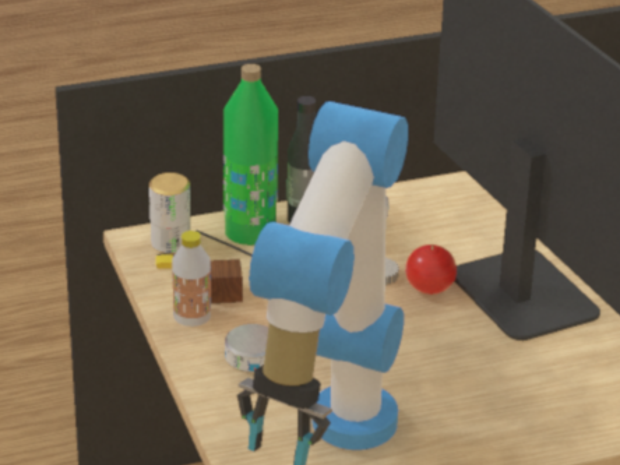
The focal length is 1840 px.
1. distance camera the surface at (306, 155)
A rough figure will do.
Somewhere near 3.1 m.
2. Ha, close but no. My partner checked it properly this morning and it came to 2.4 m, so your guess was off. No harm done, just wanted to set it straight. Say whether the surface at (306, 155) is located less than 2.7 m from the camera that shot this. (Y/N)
Y.
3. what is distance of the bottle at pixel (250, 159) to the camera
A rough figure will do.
Depth: 2.4 m.
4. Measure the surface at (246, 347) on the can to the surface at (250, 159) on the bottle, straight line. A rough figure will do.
I get 0.3 m.
